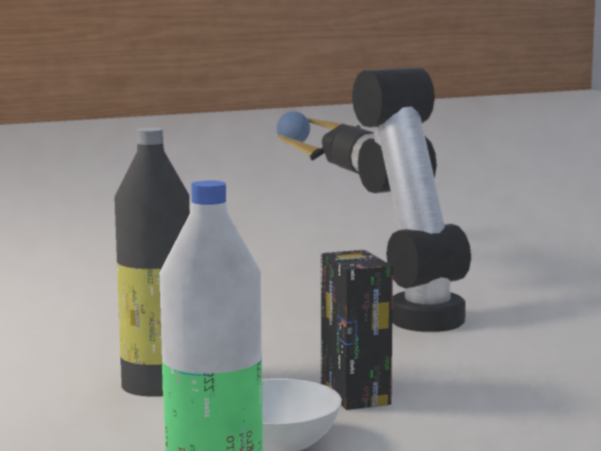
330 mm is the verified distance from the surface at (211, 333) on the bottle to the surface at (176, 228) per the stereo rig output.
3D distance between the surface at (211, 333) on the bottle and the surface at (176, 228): 330 mm.
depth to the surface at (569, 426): 1123 mm.
